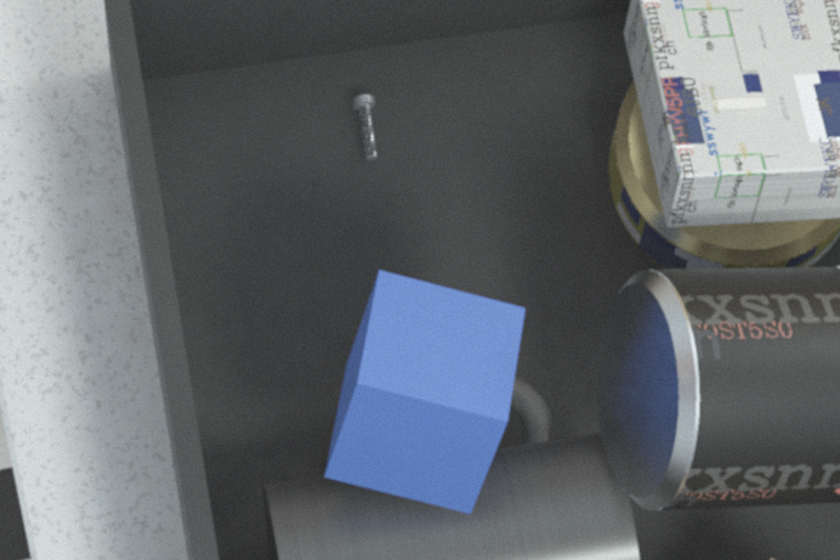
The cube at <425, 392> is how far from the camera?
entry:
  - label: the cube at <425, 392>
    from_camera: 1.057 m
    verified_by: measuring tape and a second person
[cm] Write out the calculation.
Distance ≈ 105.7 cm, as given
So the depth is 105.7 cm.
